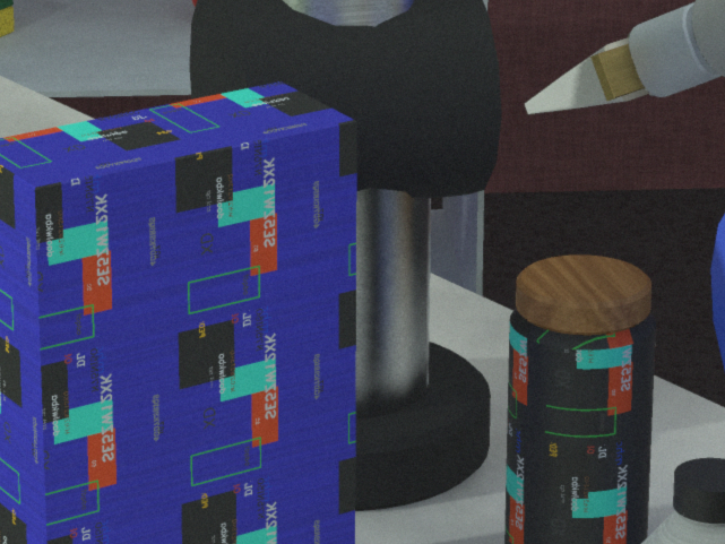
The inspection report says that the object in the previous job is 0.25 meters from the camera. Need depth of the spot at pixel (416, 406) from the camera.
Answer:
1.6 meters
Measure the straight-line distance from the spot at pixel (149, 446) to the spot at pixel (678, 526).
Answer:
0.2 meters
